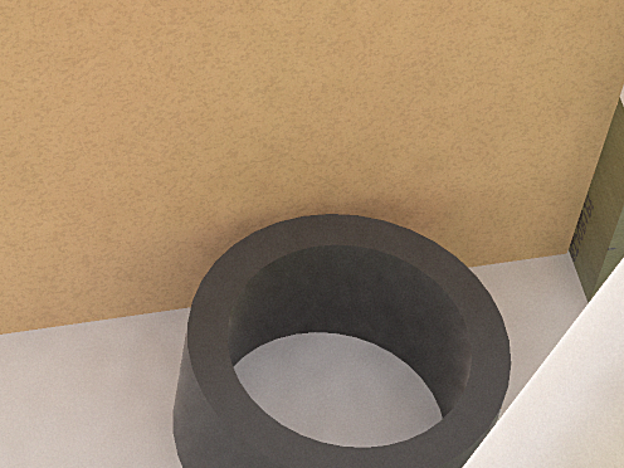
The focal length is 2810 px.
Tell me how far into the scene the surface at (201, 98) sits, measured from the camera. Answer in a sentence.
The distance between the lens and the surface at (201, 98) is 33 in.

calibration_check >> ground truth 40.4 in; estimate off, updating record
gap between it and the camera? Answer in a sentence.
Seen from the camera, the surface at (201, 98) lies at a depth of 40.4 in.

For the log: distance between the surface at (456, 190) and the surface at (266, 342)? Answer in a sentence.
From the surface at (456, 190) to the surface at (266, 342) it is 3.8 in.

